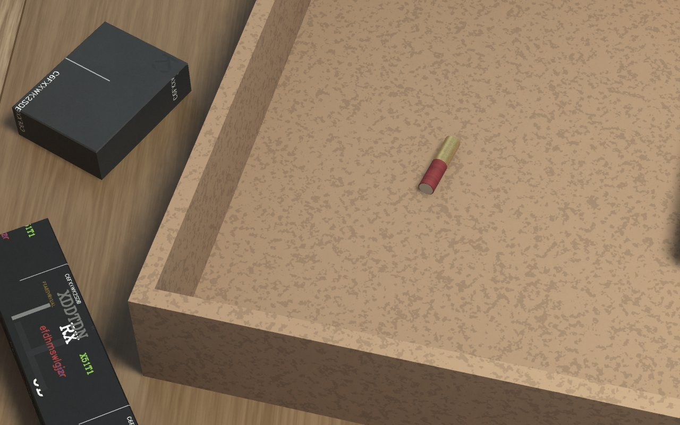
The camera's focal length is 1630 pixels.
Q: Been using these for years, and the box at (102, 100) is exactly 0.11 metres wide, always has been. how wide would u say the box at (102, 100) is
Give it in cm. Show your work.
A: Physical size = 11.0 cm (as stated)
Answer: 11.0 cm
